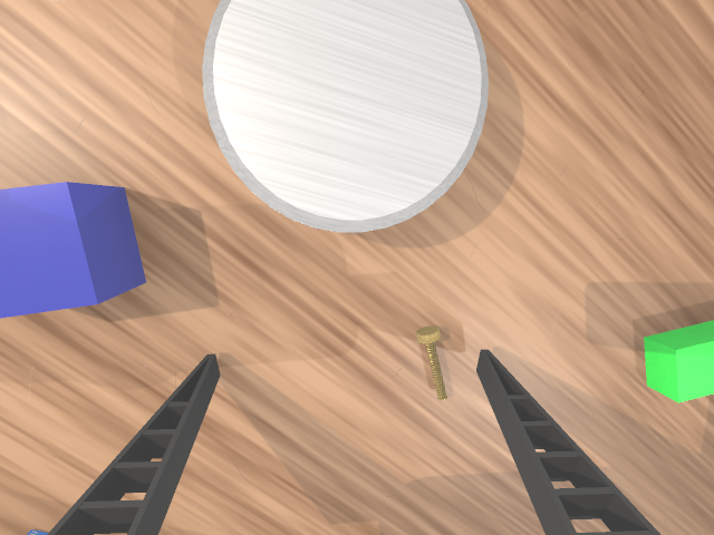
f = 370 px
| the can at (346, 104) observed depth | 0.11 m. |
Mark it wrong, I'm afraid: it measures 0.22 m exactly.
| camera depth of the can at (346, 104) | 0.22 m. |
